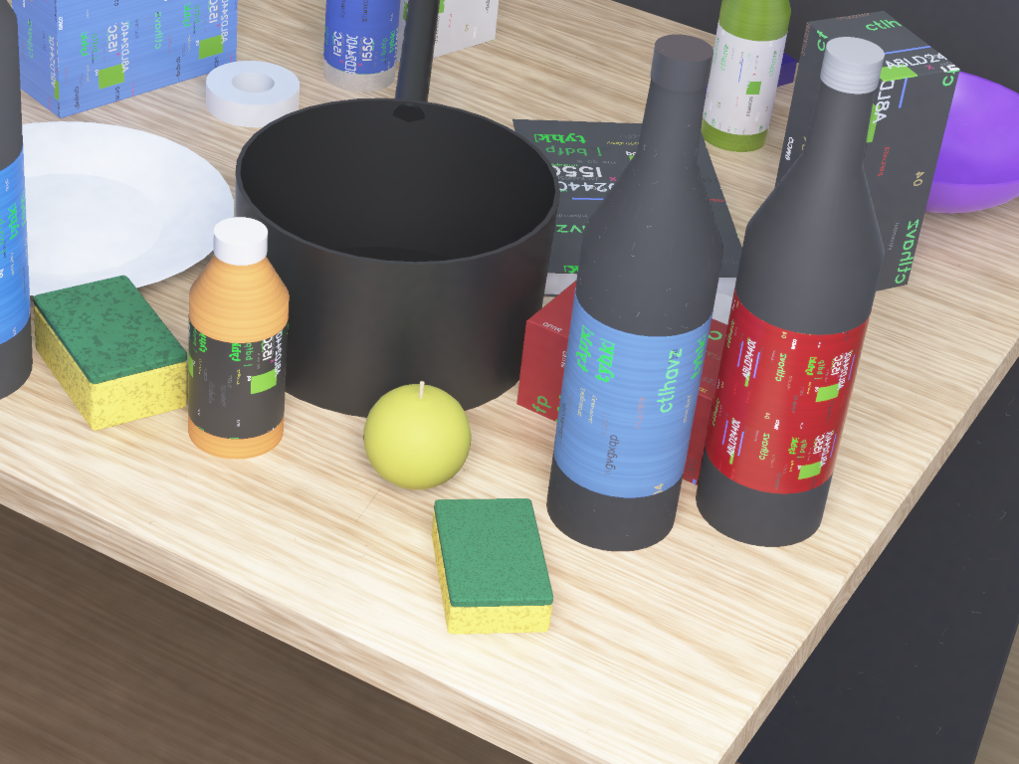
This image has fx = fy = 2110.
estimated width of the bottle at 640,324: 7.4 cm
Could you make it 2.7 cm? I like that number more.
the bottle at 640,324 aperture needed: 7.4 cm
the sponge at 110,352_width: 8.2 cm
